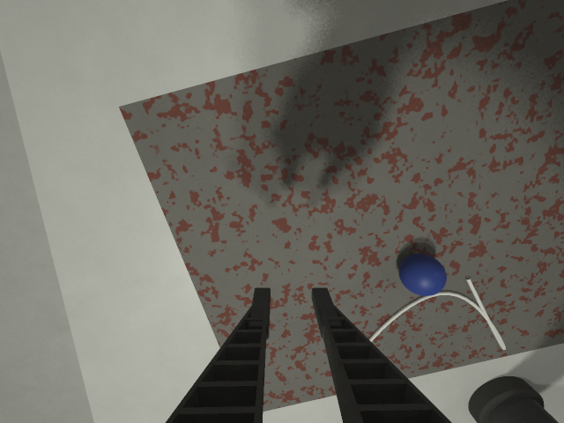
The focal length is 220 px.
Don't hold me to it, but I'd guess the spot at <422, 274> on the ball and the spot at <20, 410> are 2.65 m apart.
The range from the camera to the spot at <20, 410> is 1.1 m.
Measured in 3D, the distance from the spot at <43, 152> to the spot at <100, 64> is 0.1 m.
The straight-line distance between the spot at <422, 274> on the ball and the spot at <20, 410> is 1.9 m.
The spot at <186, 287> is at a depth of 0.25 m.
